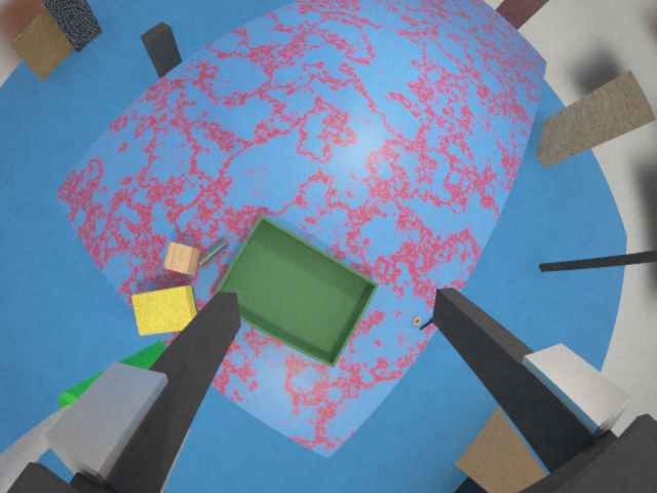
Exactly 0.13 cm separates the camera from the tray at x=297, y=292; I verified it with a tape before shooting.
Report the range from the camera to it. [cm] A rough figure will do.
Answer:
That 0.13 cm doesn't fit this picture. I'd estimate 37 cm.
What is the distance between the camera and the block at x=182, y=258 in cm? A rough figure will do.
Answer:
31 cm.
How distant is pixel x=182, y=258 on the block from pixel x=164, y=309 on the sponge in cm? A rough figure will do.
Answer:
8 cm.
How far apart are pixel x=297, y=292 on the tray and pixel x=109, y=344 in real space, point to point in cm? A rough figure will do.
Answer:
148 cm.
